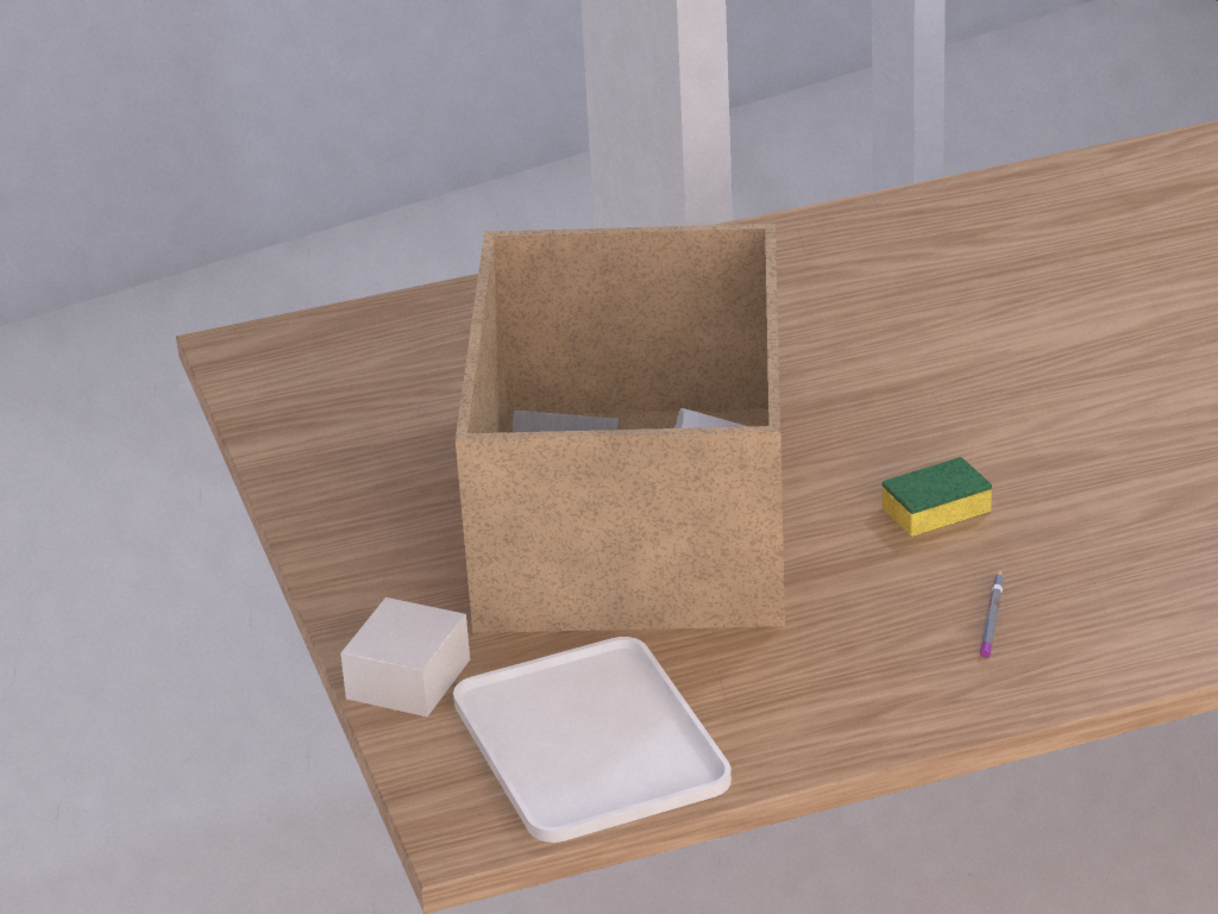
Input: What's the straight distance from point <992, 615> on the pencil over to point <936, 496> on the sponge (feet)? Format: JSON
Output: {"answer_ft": 0.6}
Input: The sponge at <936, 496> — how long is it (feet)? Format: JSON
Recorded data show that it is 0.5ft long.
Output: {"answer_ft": 0.5}
